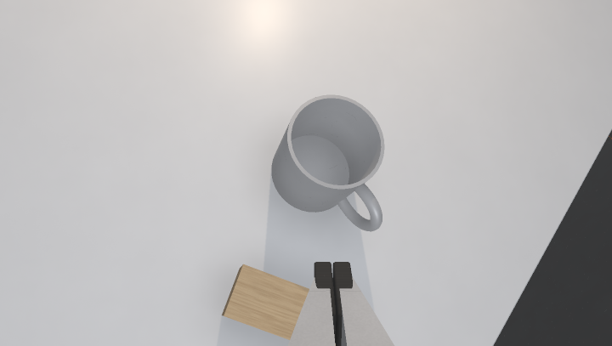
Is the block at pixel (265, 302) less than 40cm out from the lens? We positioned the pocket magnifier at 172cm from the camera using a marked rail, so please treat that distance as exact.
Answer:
yes
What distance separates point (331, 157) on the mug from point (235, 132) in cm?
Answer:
approx 10cm
